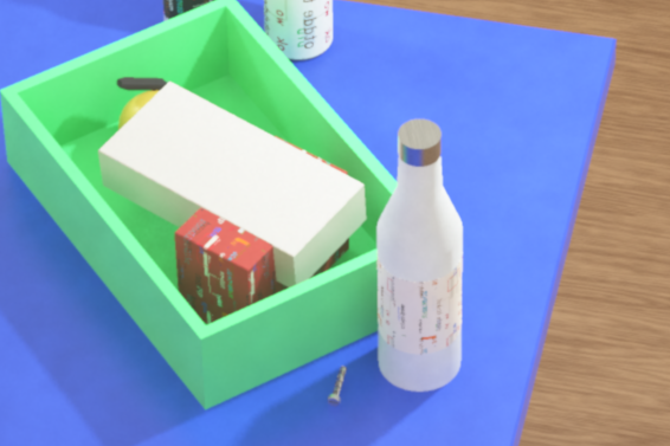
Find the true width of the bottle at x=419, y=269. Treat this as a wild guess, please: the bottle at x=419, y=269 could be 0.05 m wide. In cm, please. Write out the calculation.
Depth ≈ 278.4 cm
Opposite edges: (378, 254), (461, 254)
Apparent size = 461 − 378 = 83 px
Focal length ≈ 3970 px
Actual size = depth × apparent size / focal length = 278.4 × 83 / 3970 = 5.8 cm
